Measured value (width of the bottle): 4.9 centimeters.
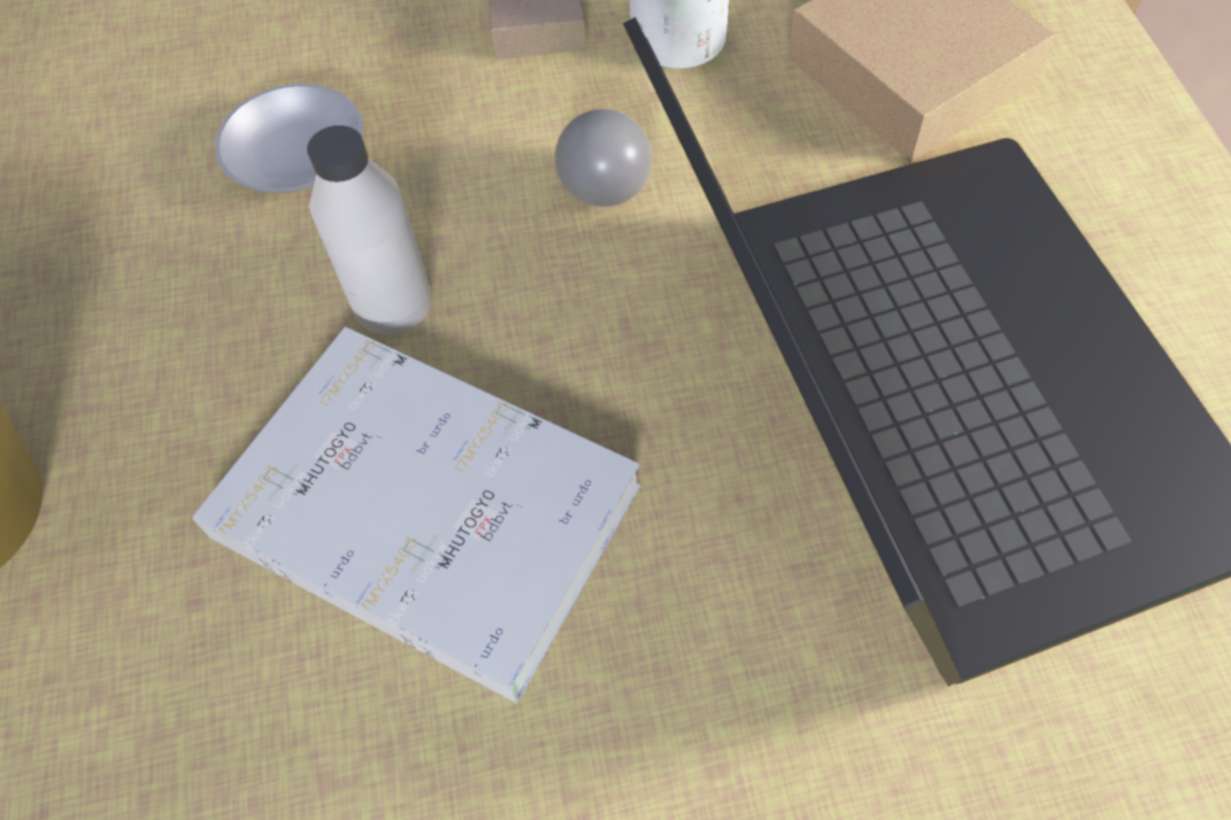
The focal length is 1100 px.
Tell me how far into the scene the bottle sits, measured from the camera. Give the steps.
Real size ≈ 4.9 cm, as given
Edges: (325, 245), (406, 212)
Apparent size = √((406 - 325)² + (245 - 212)²) = 87 px
Depth = focal length · real size / apparent size = 1100 · 4.9 / 87 = 62.0 cm
